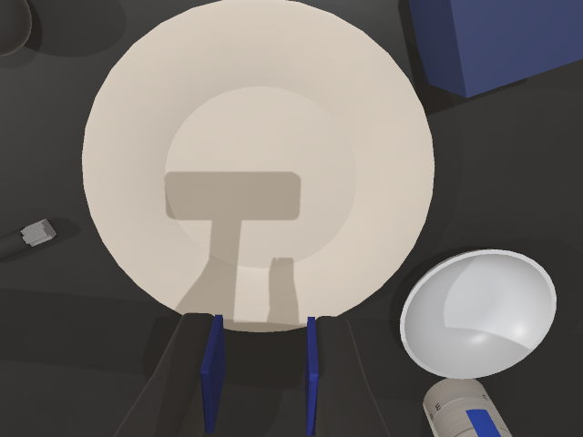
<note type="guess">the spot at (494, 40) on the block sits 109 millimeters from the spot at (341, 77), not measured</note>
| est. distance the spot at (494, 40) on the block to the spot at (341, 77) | 79 millimeters |
